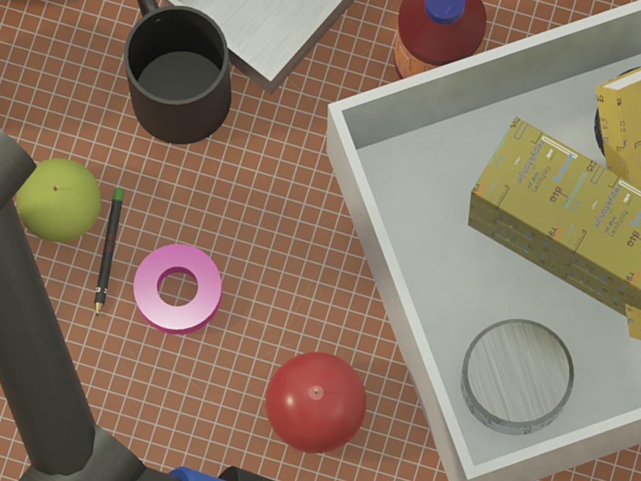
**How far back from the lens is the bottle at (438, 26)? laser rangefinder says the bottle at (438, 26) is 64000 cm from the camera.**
About 211 cm, going by the photo. Is 64000 cm a typo?

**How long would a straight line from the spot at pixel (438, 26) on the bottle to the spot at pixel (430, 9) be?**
2 cm

